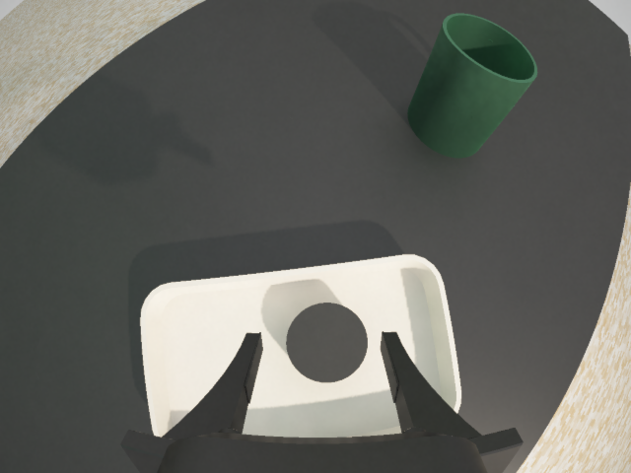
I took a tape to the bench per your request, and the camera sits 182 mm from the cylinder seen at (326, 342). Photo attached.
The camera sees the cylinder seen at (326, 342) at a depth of 182 mm.
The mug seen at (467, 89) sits 182 mm from the camera.
